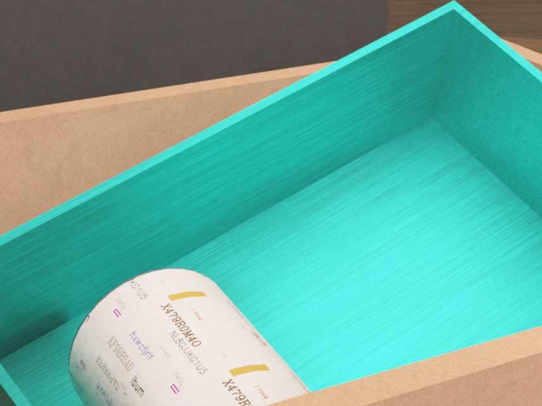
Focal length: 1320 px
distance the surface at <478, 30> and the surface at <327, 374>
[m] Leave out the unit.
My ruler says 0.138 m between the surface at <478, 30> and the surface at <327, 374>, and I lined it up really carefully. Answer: 0.138
